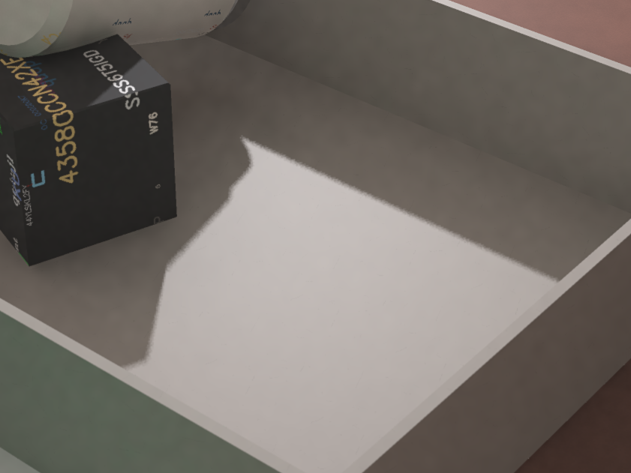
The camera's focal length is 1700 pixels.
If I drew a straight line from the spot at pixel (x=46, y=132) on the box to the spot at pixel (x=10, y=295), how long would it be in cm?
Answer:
7.5 centimeters
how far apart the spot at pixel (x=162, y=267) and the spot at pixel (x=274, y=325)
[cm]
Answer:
6.6 centimeters
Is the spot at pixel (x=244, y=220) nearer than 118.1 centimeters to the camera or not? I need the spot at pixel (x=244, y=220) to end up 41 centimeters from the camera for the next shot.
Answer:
Yep
